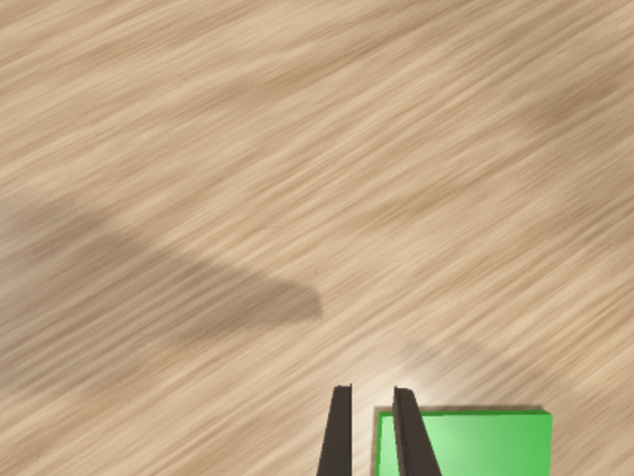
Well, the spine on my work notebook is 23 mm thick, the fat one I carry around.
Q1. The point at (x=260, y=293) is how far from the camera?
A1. 182 mm

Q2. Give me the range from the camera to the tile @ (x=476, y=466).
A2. 191 mm

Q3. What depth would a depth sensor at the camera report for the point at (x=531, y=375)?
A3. 201 mm

